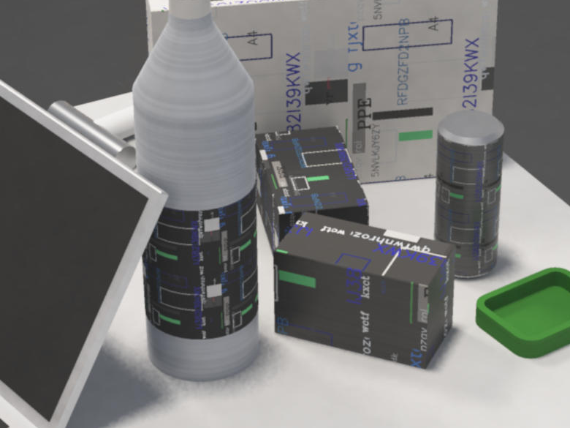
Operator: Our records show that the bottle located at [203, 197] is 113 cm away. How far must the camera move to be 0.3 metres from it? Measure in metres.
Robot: 0.83
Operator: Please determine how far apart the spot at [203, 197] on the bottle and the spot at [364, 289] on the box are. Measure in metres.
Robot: 0.12
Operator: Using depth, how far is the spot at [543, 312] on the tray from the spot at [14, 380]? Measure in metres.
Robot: 0.33
